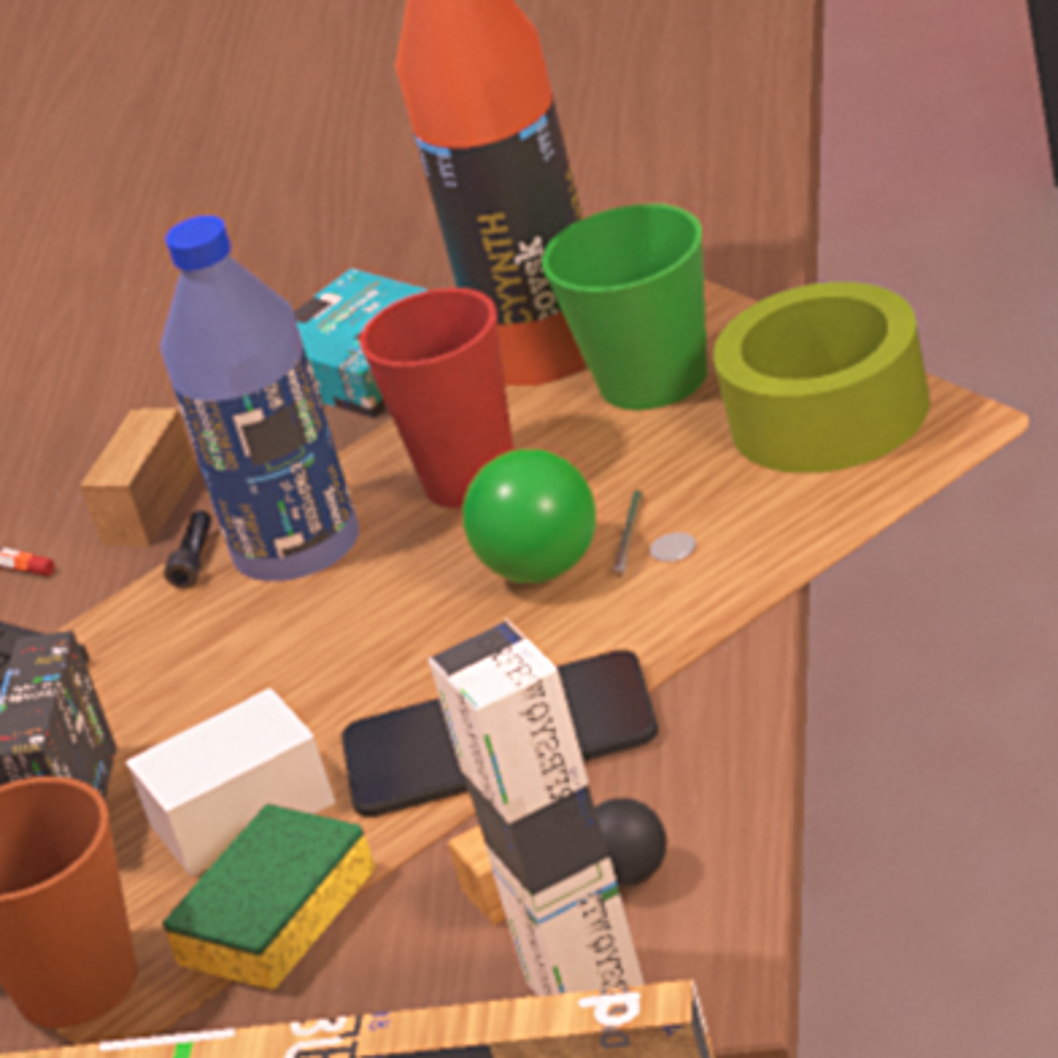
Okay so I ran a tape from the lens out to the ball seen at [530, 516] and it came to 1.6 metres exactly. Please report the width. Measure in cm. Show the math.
Depth = 160.0 cm (as stated)
Endpoints: (465, 515), (595, 515)
Apparent size = 595 - 465 = 130 px
Focal length ≈ 3430 px
Actual size = depth · apparent size / focal length = 160.0 · 130 / 3430 = 6.1 cm
